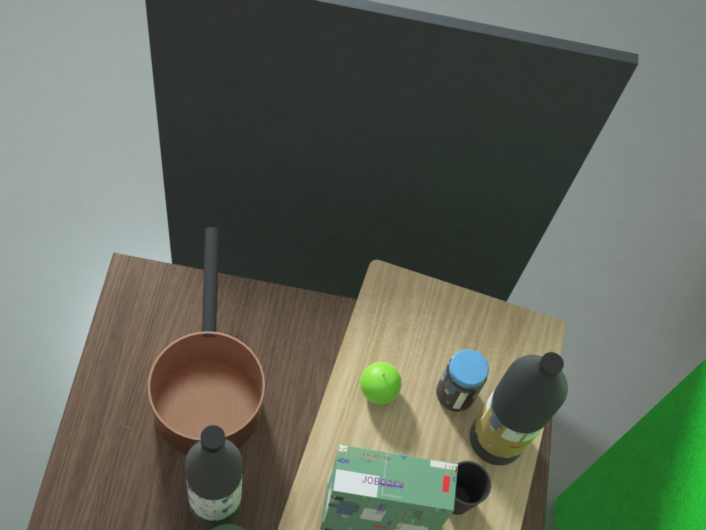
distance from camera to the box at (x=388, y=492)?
About 4.4 ft
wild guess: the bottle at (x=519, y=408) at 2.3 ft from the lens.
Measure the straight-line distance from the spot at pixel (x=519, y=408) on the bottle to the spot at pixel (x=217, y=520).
About 1.5 ft
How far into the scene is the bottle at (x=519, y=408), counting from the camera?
About 4.5 ft
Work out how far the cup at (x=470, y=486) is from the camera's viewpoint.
About 5 ft
